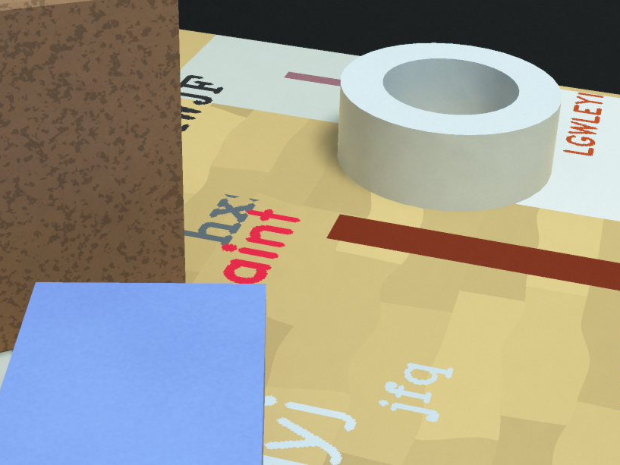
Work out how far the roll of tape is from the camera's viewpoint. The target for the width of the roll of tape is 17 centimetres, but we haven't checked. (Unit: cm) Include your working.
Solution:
Physical size ≈ 4.9 cm
Endpoints: (339, 118), (556, 135)
Apparent size = √((556 − 339)² + (135 − 118)²) = 218 px
Focal length ≈ 1190 px
Depth = focal length × physical size / apparent size = 1190 × 4.9 / 218 = 26.7 cm
